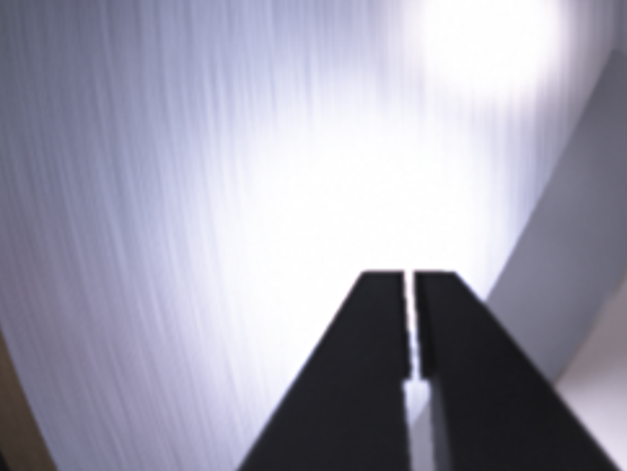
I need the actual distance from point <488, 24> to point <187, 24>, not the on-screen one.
I get 7.8 cm.
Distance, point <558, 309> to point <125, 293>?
Looks like 14.1 cm.
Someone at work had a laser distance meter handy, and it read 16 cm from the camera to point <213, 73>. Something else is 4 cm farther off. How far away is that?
It works out to 20 cm.
